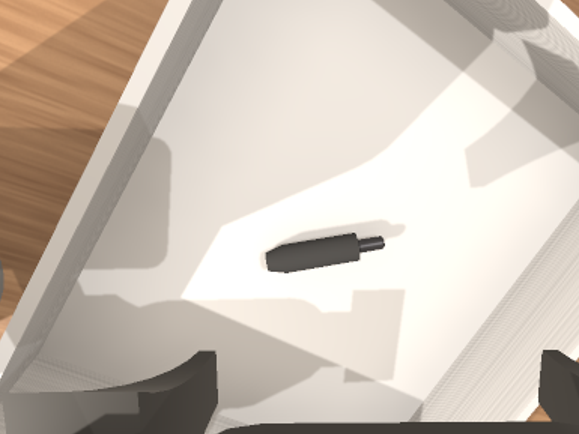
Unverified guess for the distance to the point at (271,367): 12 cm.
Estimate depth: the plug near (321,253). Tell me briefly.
Roughly 17.6 cm.
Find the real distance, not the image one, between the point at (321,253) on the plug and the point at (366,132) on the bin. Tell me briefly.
I get 4.9 cm.
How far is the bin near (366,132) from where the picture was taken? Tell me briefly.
Somewhere near 17.3 cm.
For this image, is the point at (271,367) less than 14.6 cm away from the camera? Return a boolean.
false
